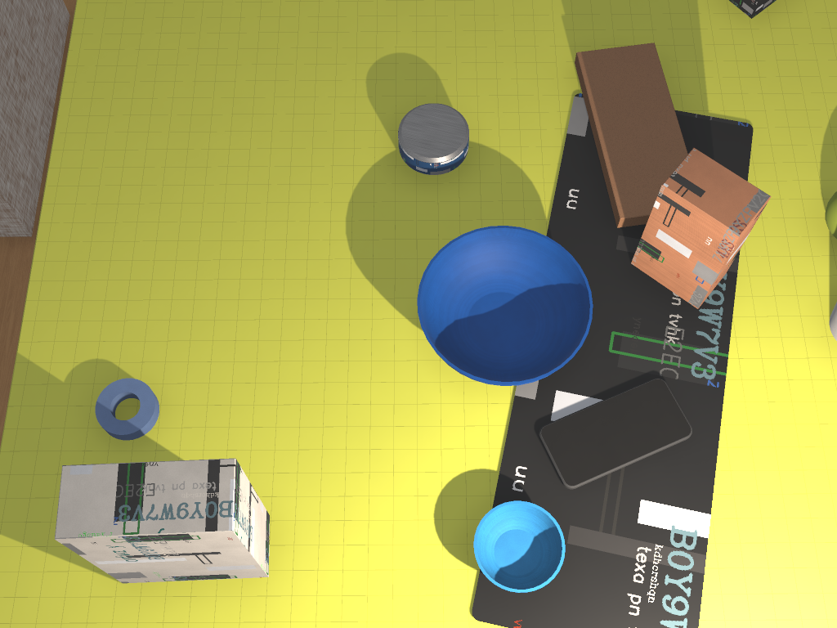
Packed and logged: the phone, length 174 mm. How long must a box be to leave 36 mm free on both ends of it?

Going by the figure you gave, it's 246 mm.

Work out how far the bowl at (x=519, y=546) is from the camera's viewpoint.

1197 mm from the camera.

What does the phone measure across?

83 mm

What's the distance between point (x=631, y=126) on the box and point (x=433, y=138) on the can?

I get 273 mm.

